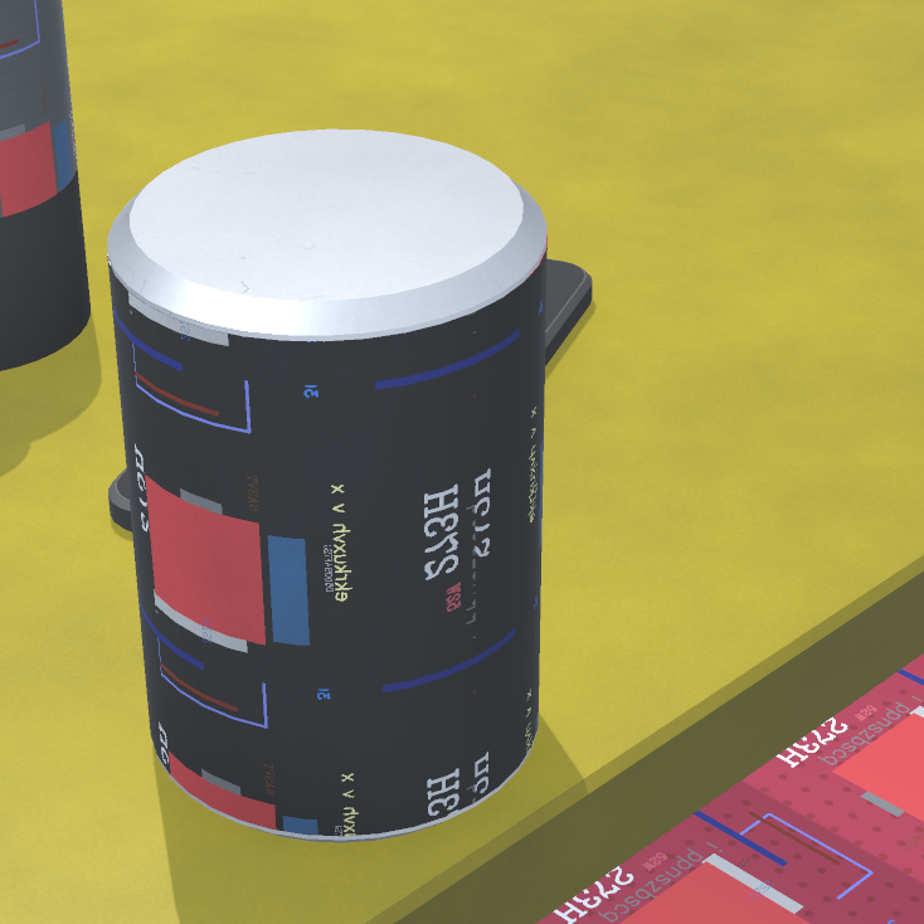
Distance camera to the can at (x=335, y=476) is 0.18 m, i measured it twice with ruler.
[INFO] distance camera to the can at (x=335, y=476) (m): 0.18
